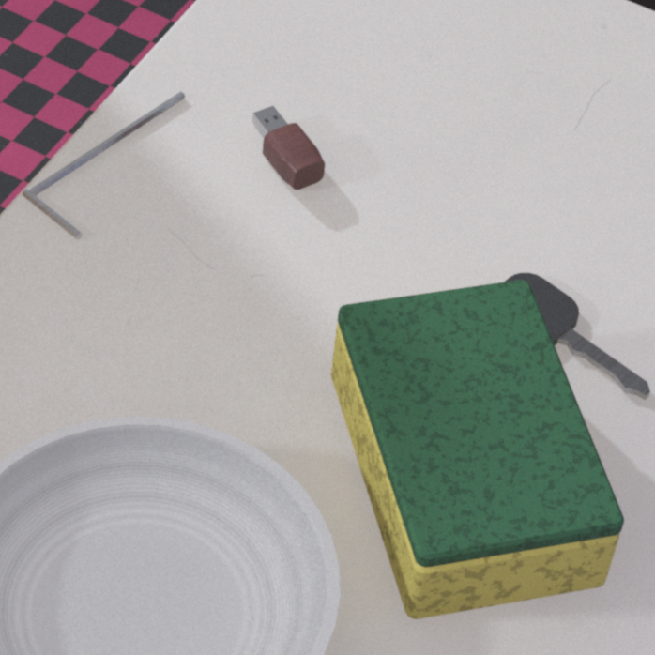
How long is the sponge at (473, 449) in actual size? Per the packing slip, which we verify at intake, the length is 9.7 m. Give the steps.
9.7 m can't be right, so I'll go by the picture.
Distance ≈ 63.9 cm
Endpoints: (428, 293), (525, 599)
Span in the image = √((525 - 428)² + (599 - 293)²) = 321 px
Focal length ≈ 2180 px
True span = distance × span in the image / focal length = 63.9 × 321 / 2180 = 9.4 cm
